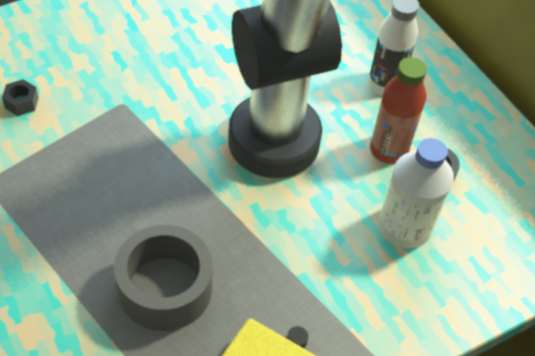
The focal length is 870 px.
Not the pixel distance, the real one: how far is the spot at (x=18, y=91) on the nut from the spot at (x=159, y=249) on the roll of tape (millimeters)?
301 millimeters
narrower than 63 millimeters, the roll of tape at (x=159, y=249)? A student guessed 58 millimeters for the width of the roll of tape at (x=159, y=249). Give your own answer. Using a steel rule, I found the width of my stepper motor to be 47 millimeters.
No
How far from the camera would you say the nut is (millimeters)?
1091 millimeters
